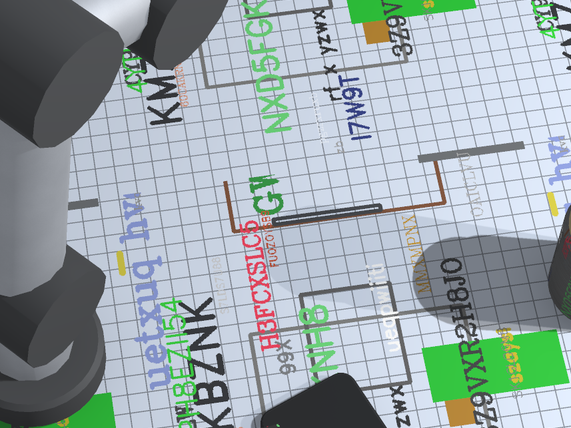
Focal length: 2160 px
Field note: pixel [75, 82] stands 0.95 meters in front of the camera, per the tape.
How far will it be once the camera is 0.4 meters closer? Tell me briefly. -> That comes to 0.55 meters.
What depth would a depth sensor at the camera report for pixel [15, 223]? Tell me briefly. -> The distance from the camera to pixel [15, 223] is 1.04 meters.
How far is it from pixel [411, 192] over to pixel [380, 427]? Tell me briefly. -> The vector from pixel [411, 192] to pixel [380, 427] has a length of 0.15 meters.
